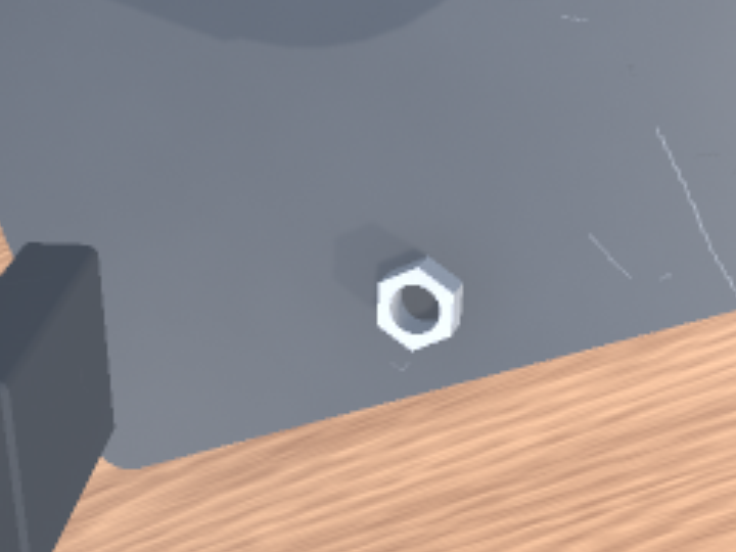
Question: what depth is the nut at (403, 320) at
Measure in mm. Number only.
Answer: 302

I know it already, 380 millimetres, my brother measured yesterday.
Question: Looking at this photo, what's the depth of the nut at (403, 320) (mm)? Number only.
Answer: 380

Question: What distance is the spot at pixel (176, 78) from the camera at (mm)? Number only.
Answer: 386

